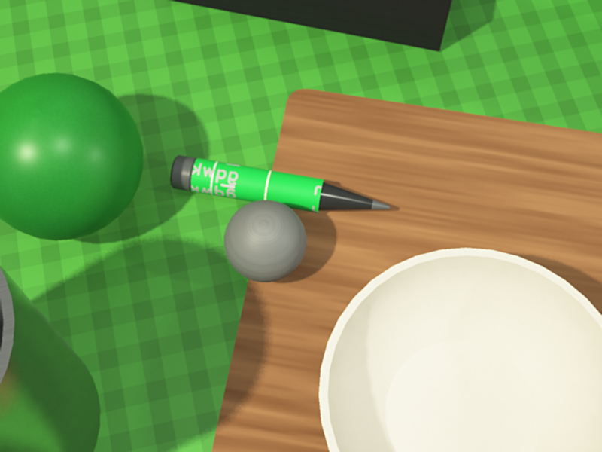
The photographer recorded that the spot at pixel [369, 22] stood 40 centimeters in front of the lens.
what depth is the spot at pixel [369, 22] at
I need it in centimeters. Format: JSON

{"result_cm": 40}

